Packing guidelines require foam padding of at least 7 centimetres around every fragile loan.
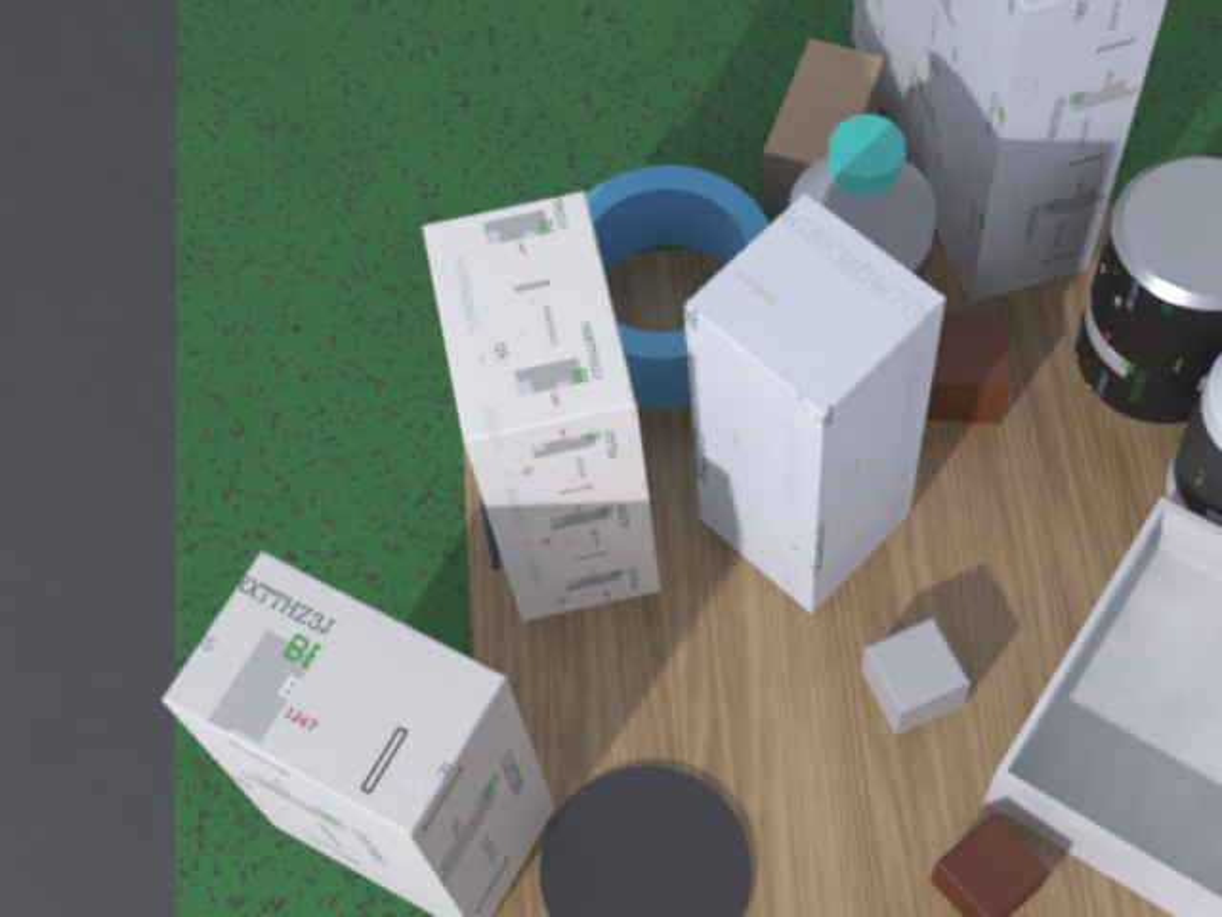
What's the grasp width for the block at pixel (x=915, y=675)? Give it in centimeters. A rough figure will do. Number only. 4
